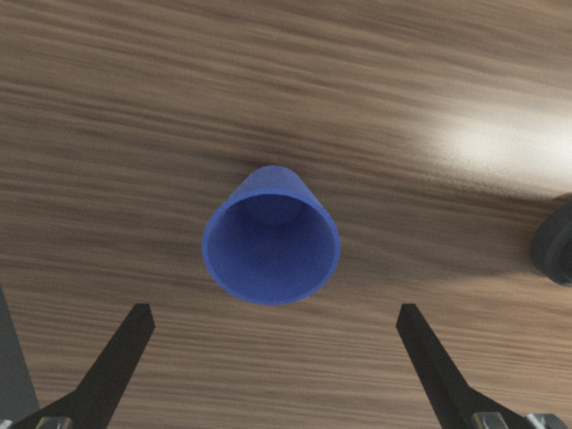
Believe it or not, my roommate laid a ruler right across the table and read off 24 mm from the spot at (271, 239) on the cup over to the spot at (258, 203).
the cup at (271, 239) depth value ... 163 mm
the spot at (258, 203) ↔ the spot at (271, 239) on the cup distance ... 24 mm
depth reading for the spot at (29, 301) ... 201 mm
